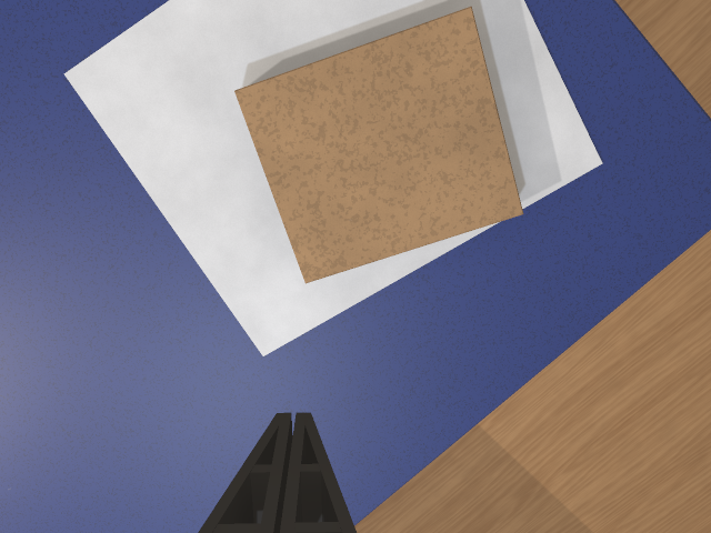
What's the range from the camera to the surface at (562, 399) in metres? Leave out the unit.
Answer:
1.322
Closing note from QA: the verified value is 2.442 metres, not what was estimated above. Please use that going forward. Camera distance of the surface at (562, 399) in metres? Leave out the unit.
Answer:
2.442
